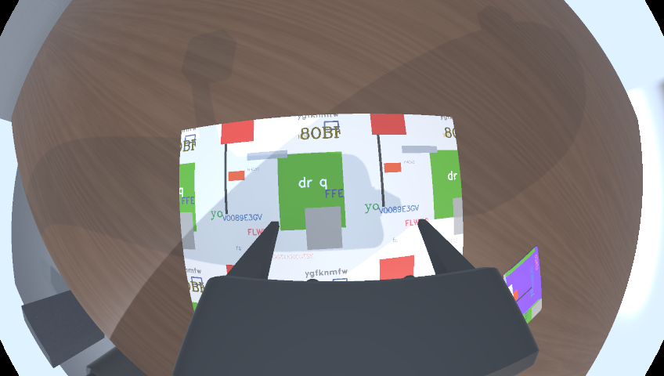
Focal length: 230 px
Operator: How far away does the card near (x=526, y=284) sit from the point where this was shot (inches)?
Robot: approx. 5.9 in
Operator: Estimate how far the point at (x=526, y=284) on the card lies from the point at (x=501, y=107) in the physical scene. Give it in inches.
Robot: approx. 6.7 in
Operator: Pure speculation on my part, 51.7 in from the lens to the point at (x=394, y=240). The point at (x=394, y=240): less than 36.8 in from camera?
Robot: yes
